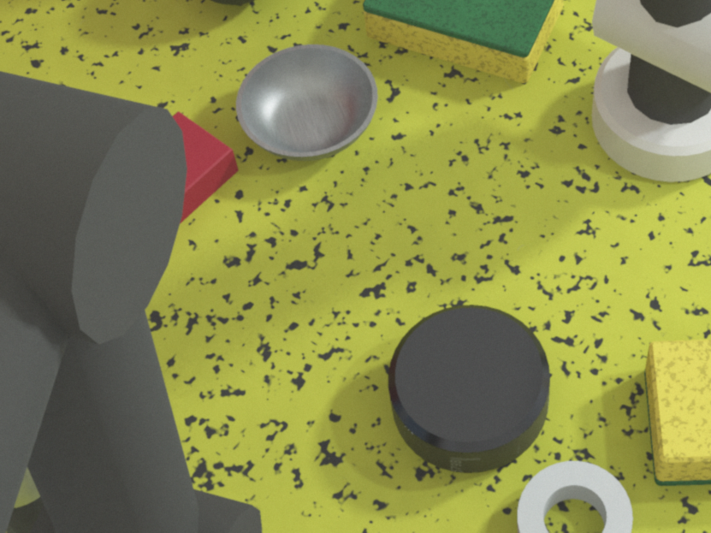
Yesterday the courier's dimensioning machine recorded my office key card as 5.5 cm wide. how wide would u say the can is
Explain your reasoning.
Depth ≈ 71.6 cm
Endpoints: (388, 388), (549, 388)
Apparent size = 549 - 388 = 161 px
Focal length ≈ 1380 px
Actual size = depth · apparent size / focal length = 71.6 · 161 / 1380 = 8.4 cm
